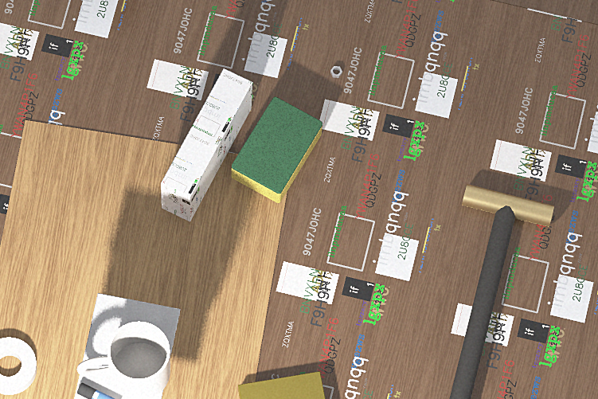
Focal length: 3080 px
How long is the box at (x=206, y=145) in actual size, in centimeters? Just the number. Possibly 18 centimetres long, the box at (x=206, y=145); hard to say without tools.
19
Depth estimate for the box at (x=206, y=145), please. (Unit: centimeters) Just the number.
371
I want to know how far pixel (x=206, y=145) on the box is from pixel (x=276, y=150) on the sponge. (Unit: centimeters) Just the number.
10
